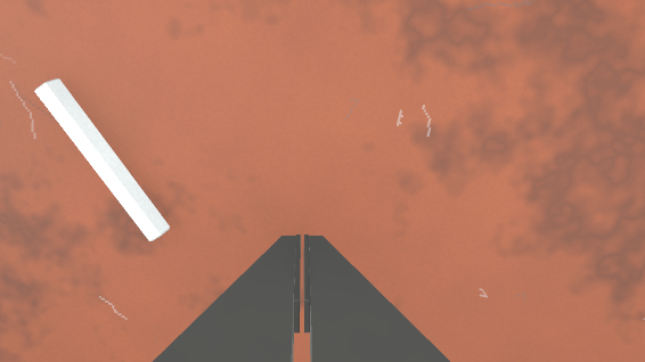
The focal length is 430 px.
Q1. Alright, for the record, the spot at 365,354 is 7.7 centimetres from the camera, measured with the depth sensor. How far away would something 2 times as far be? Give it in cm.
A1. 15.4

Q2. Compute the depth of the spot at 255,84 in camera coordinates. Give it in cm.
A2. 11.9

